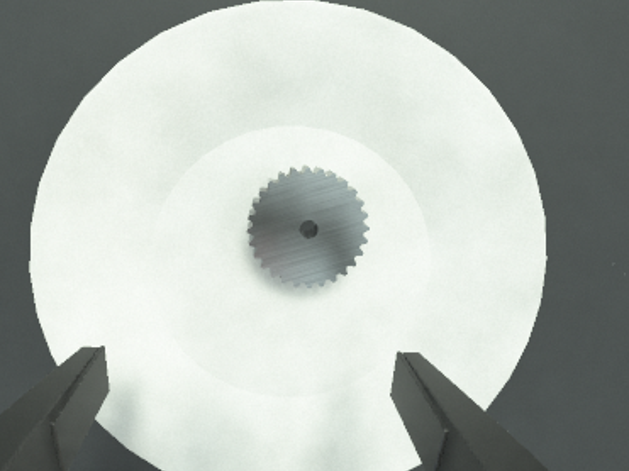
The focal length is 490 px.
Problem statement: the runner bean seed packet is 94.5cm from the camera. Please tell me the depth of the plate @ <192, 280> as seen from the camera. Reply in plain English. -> It's roughly 16.9cm from the lens.
